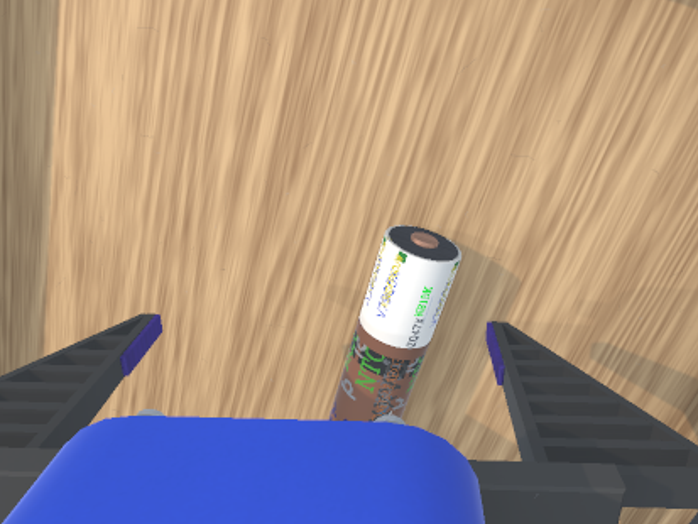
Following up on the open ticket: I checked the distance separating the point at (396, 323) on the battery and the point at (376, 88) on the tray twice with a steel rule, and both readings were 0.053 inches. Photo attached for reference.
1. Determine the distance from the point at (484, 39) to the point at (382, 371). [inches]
about 3.5 inches
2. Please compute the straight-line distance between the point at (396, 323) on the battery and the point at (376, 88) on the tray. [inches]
Roughly 2.4 inches. The 0.053 inches figure must have the wrong number or unit.
